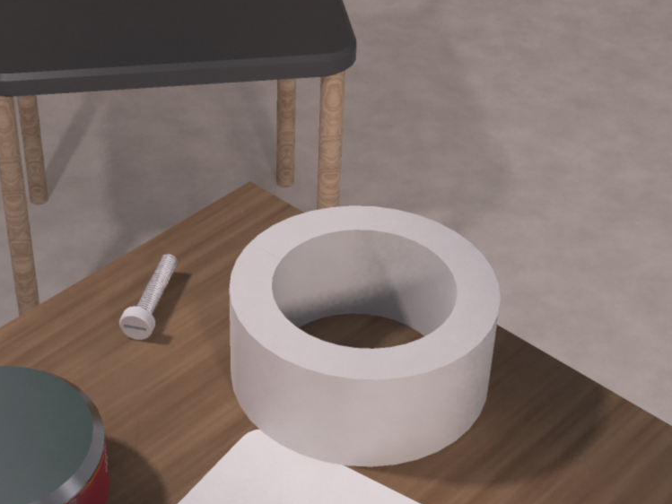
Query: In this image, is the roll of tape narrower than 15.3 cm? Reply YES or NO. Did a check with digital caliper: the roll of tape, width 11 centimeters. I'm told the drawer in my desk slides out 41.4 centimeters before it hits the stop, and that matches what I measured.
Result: YES
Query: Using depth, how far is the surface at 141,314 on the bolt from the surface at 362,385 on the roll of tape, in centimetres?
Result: Around 12.7 cm
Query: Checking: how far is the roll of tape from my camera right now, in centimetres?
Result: Around 55.3 cm
